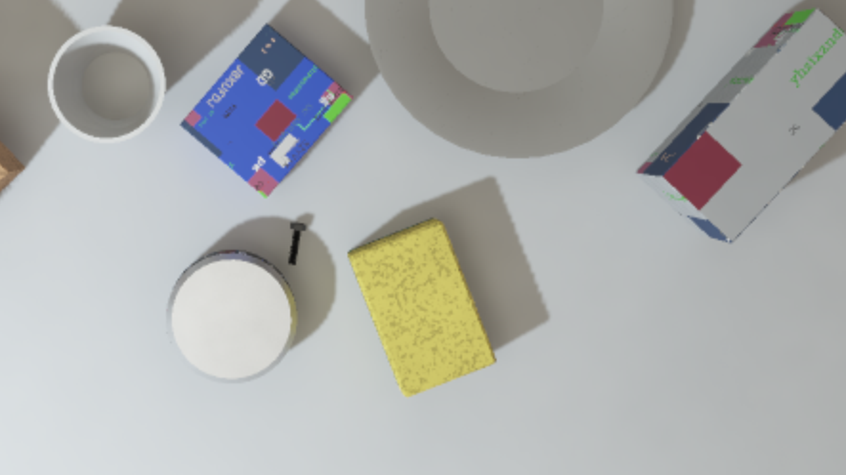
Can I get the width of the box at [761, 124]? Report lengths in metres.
0.078 m.
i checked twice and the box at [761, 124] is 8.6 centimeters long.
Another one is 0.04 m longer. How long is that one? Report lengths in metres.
0.126 m.
